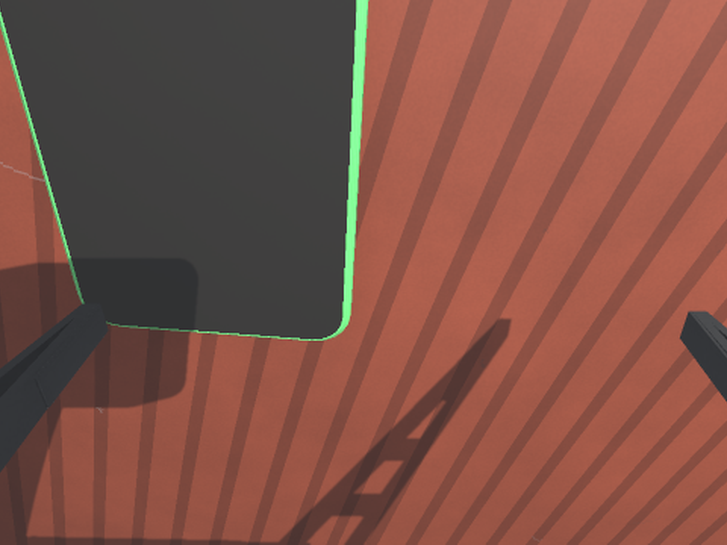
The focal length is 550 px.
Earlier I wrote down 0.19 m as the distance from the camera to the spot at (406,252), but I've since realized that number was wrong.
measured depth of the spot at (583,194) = 0.136 m.
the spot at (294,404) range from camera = 0.184 m.
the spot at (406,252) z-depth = 0.148 m.
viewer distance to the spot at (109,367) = 0.179 m.
